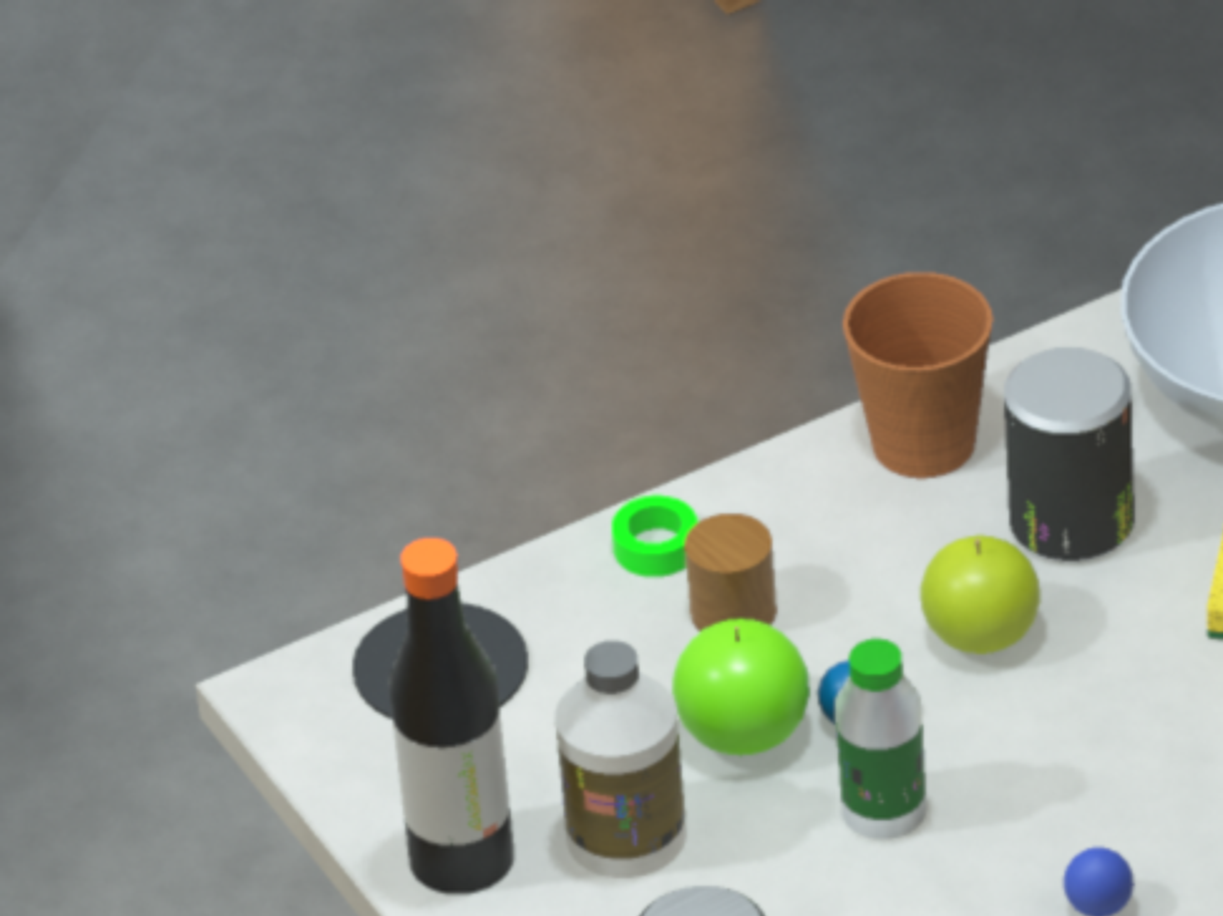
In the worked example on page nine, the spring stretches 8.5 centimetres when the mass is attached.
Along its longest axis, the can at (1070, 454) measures 13 centimetres.
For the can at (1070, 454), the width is 7 centimetres.
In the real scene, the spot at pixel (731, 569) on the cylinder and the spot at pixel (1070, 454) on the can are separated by 21 centimetres, point to point.
